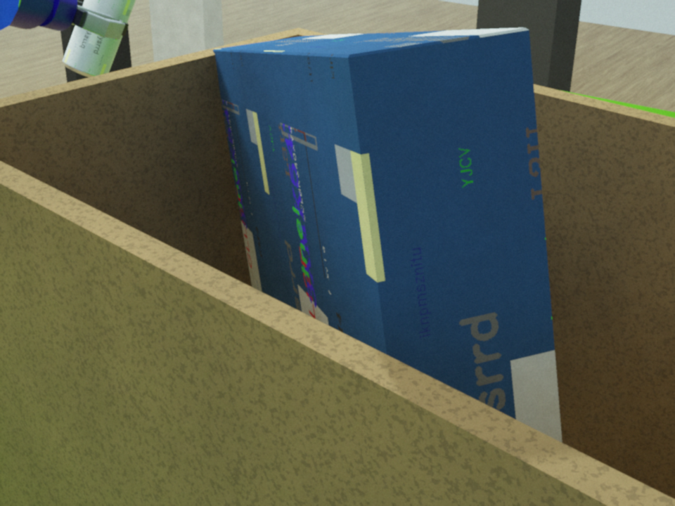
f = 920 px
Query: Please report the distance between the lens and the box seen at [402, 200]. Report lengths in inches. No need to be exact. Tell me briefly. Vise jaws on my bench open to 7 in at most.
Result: 11 in from the camera.
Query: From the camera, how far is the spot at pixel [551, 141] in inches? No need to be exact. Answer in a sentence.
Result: I'd say 19 in.
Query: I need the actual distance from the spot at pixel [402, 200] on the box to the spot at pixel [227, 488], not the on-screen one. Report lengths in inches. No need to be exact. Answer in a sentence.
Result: I get 5 in.
